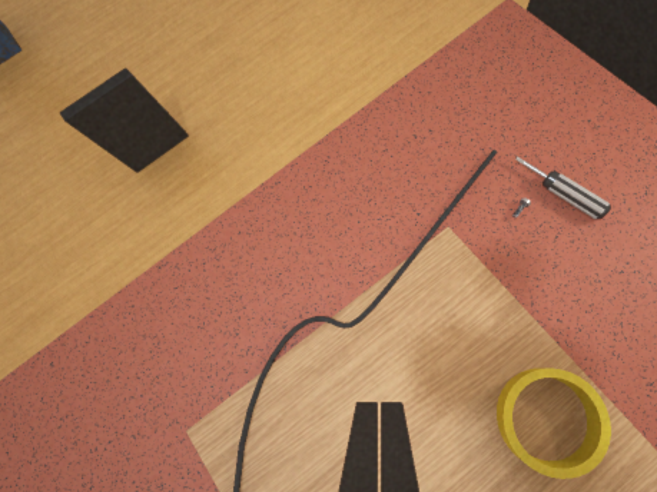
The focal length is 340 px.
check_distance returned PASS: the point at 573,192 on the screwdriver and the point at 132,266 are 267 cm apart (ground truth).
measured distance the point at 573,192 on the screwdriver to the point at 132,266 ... 267 cm.
